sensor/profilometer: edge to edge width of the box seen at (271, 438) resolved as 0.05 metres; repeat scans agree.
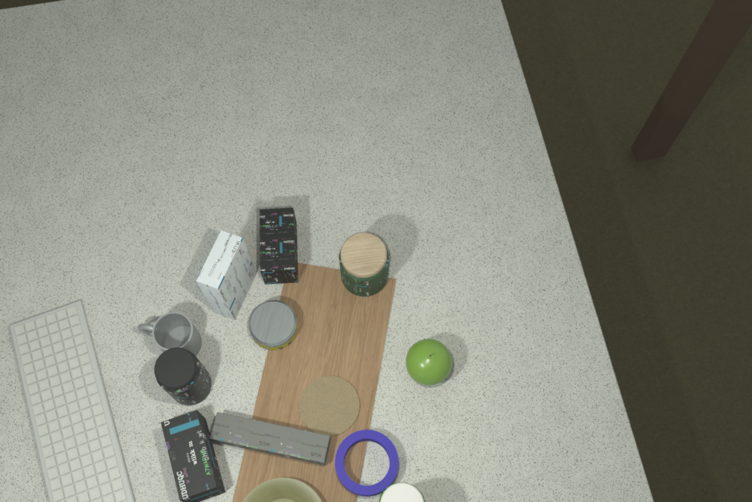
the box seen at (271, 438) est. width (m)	0.05
